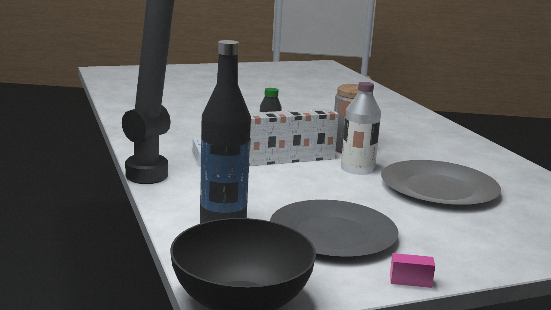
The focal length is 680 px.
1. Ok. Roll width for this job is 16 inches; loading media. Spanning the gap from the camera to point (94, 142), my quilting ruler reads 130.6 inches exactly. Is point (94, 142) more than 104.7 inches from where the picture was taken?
yes
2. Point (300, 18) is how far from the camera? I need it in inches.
The range from the camera to point (300, 18) is 113.1 inches.
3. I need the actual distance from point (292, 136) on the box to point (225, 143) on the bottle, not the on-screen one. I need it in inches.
Between point (292, 136) on the box and point (225, 143) on the bottle, the distance is 14.8 inches.
